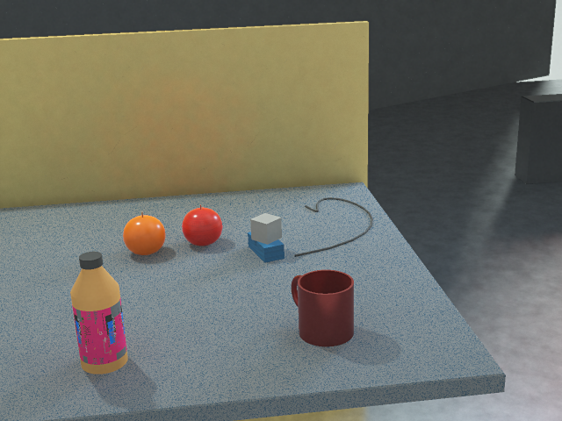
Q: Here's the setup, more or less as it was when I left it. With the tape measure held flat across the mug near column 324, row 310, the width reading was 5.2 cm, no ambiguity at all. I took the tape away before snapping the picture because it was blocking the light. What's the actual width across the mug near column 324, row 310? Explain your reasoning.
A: True size ≈ 5.2 cm (from the question)
There's nothing to calculate: the width is 5.2 cm.
